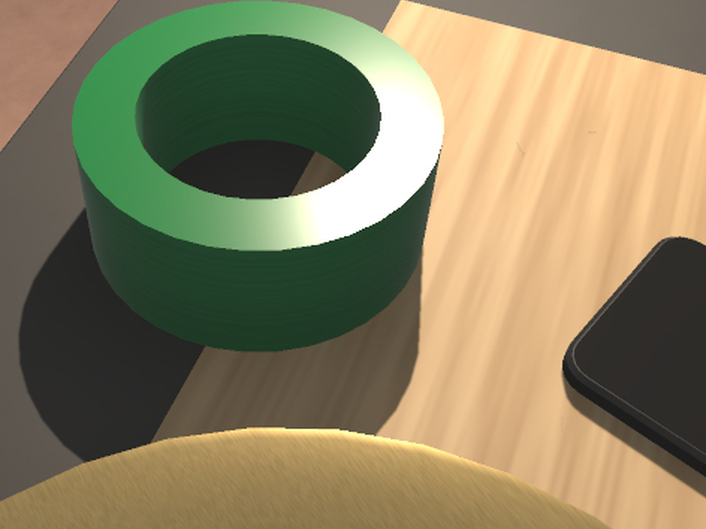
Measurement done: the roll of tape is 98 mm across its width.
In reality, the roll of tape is 98 mm wide.
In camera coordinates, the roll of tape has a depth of 256 mm.
